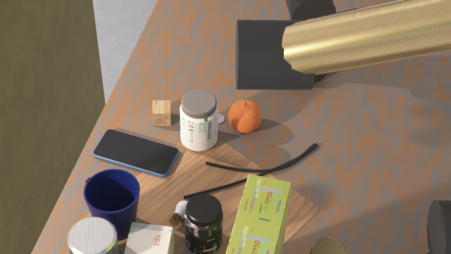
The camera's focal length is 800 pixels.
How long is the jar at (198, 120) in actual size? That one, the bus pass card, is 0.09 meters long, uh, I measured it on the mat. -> 0.11 meters
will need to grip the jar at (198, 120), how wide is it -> 0.07 meters
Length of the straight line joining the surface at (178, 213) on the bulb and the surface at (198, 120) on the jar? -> 0.17 meters
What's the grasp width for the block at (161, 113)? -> 0.04 meters
